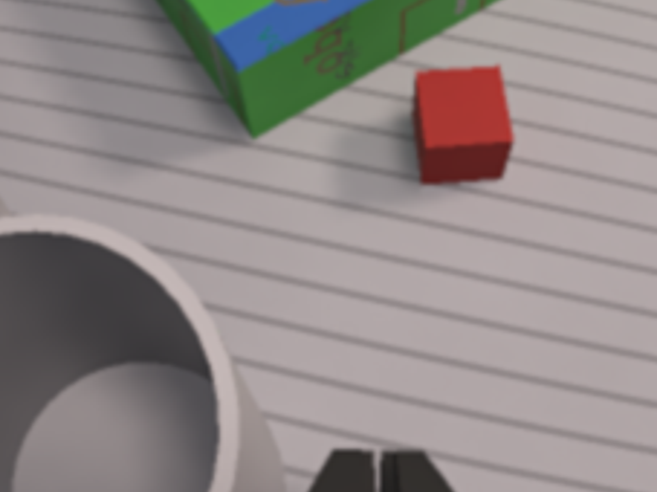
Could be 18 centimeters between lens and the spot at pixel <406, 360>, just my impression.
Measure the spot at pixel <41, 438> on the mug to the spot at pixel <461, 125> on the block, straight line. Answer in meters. 0.137 m.
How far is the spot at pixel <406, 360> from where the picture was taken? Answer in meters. 0.238 m.
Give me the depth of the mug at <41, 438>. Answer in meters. 0.228 m.
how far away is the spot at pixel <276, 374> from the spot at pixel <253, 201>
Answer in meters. 0.05 m.
